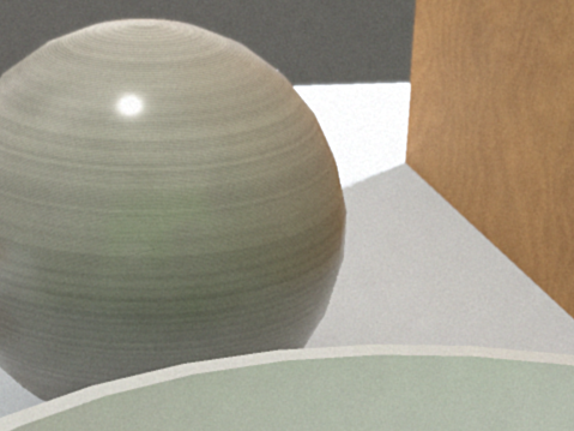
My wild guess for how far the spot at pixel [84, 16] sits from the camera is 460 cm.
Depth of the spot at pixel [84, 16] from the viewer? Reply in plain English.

Approximately 380 cm.

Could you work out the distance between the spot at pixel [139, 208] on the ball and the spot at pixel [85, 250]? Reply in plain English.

About 1 cm, straight-line.

